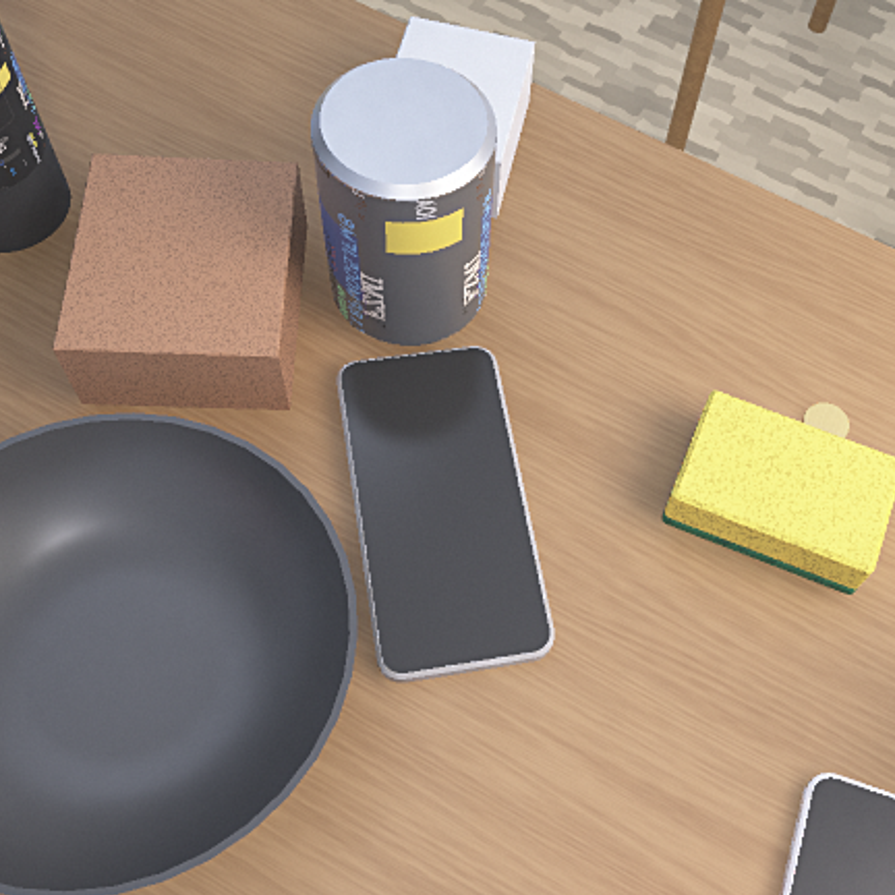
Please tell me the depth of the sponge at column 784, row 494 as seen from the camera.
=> 48.9 cm
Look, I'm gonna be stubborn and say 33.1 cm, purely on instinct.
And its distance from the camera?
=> 48.9 cm
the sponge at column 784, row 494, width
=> 6.2 cm
